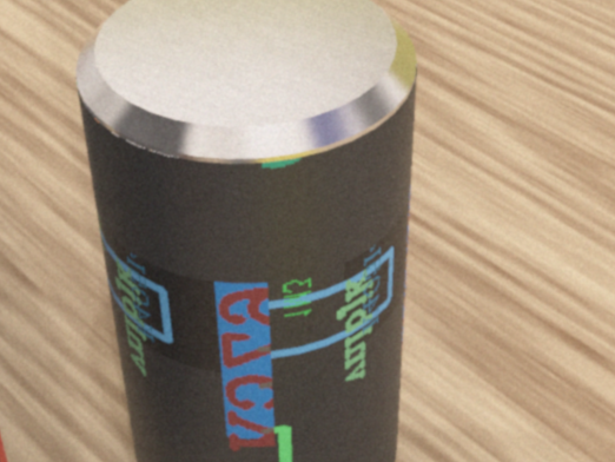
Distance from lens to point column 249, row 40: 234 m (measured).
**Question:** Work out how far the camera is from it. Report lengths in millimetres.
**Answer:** That 234 m doesn't fit this picture. I'd estimate 234 mm.

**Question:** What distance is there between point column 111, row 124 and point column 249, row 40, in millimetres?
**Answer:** Approx. 33 mm.

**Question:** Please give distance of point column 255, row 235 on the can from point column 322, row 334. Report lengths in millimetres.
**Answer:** Approx. 31 mm.

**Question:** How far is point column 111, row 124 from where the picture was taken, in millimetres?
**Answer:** Approx. 219 mm.

